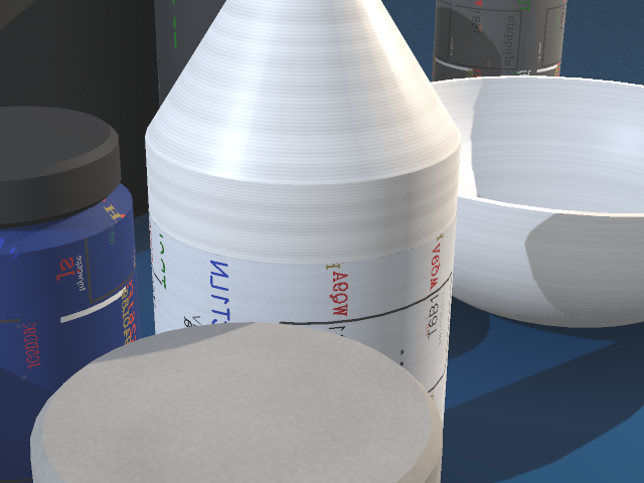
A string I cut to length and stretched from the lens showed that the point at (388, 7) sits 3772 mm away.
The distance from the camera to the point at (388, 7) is 3772 mm.
